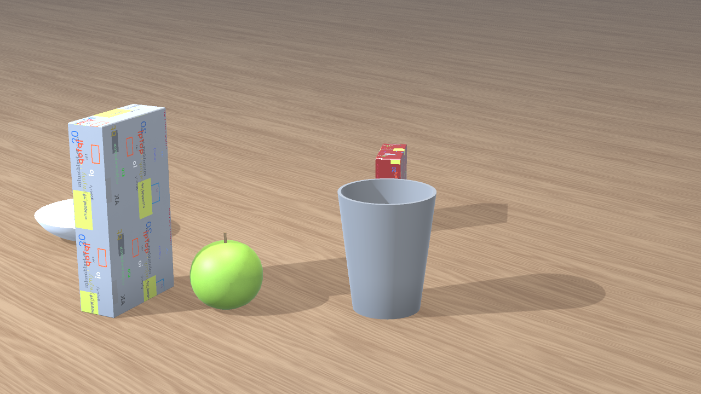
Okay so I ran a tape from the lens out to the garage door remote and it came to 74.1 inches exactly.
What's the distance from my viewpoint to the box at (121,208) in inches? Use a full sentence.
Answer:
Measured from the camera, the box at (121,208) is 42.6 inches away.
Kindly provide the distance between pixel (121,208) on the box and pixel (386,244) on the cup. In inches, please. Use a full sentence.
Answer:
The direct distance between pixel (121,208) on the box and pixel (386,244) on the cup works out to 9.6 inches.
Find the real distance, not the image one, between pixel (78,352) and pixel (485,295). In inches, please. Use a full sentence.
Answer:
In the real scene, pixel (78,352) and pixel (485,295) are separated by 15.3 inches, point to point.
